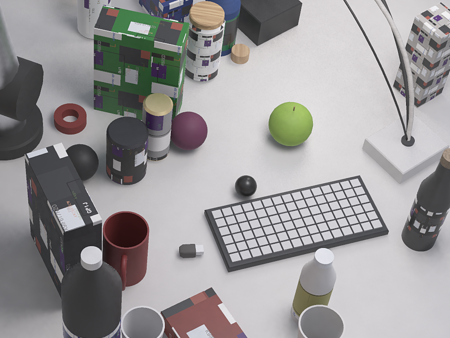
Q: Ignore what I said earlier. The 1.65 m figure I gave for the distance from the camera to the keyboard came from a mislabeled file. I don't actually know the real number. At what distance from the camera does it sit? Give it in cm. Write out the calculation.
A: Physical size ≈ 30.2 cm
Edge pixels: (215, 241), (374, 203)
Size in the image = sqrt((374 - 215)^2 + (241 - 203)^2) = 163 px
Focal length ≈ 1100 px
Depth = focal length * physical size / size in the image = 1100 * 30.2 / 163 = 203.8 cm
